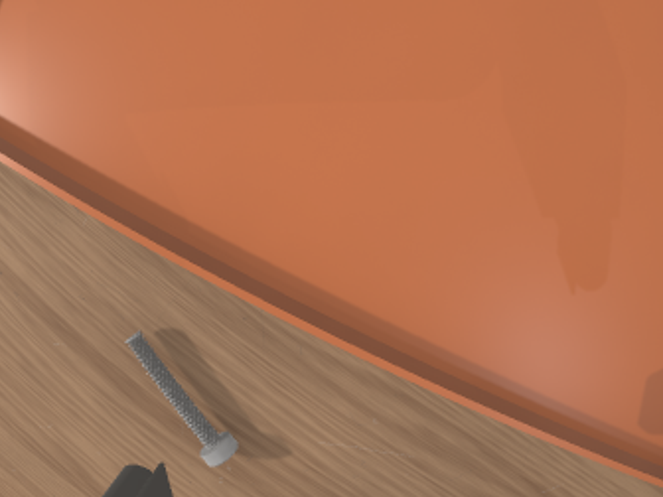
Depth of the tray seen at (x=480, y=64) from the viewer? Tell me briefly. I'd estimate 12.3 centimeters.
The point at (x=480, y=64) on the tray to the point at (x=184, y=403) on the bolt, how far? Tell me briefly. Straight line: 12.1 centimeters.
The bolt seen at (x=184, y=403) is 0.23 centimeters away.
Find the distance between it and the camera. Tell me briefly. That 0.23 centimeters doesn't fit this picture. I'd estimate 15.8 centimeters.
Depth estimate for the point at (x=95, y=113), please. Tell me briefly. Approximately 14.3 centimeters.
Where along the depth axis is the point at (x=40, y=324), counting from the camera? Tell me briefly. Estimated at 16.9 centimeters.
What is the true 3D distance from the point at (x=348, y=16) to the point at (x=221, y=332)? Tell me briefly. I get 9 centimeters.
